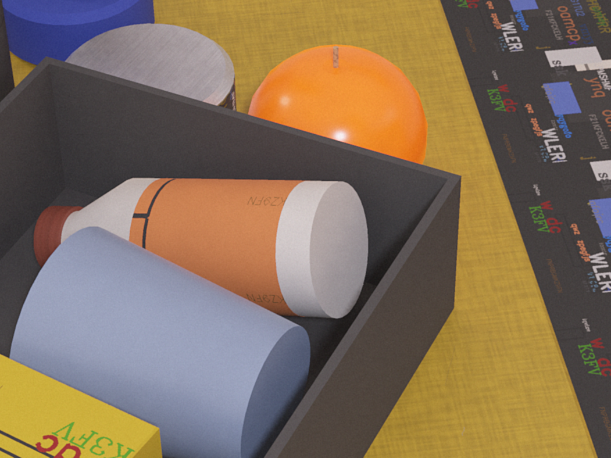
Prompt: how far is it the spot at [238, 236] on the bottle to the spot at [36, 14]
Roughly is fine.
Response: 0.24 m

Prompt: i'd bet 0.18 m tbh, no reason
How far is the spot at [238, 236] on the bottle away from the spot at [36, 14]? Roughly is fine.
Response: 0.24 m

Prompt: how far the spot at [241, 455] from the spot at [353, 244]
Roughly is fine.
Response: 0.12 m

